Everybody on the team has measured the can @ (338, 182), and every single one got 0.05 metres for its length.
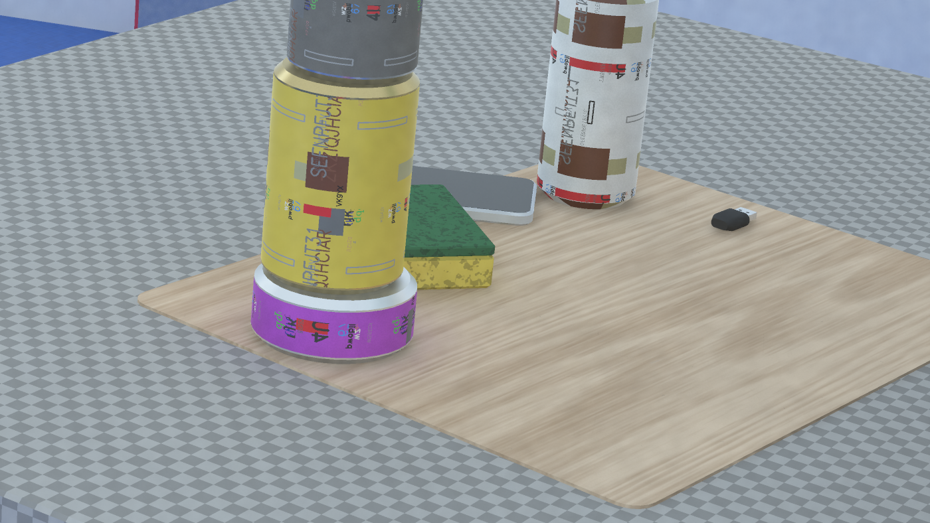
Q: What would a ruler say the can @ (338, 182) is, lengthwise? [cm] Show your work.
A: Real size ≈ 5.0 cm (as stated)
So the length is 5.0 cm.
